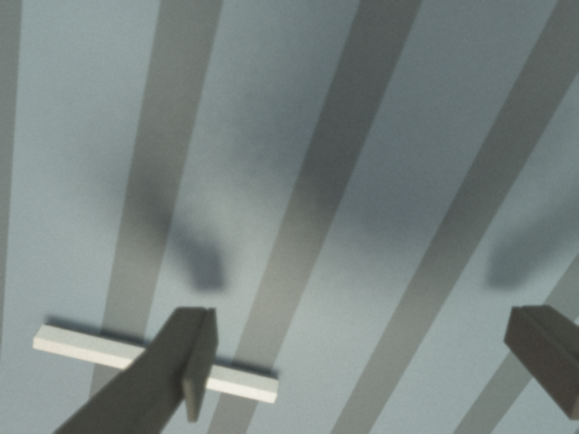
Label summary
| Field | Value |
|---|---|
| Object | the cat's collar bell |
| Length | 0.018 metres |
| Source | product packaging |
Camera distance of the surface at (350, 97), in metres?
0.093 metres
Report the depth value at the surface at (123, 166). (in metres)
0.099 metres
